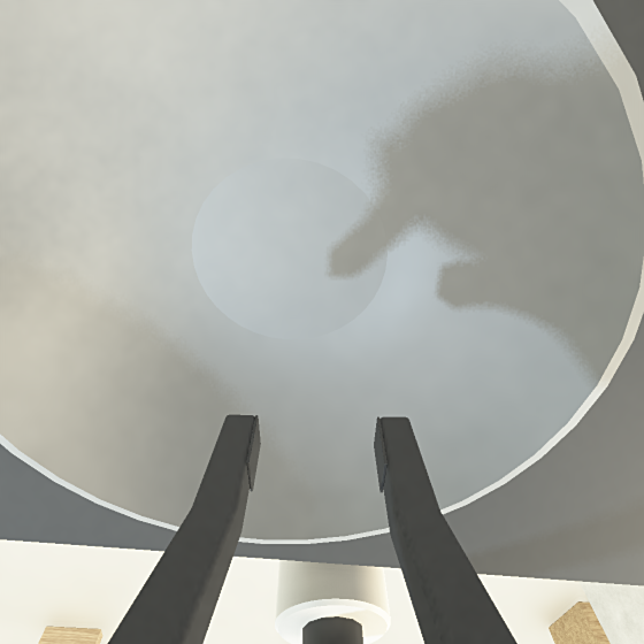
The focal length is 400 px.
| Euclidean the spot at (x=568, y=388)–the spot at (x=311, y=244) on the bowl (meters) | 0.097 |
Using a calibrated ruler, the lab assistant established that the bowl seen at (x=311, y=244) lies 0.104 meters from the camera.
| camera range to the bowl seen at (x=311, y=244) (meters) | 0.104 |
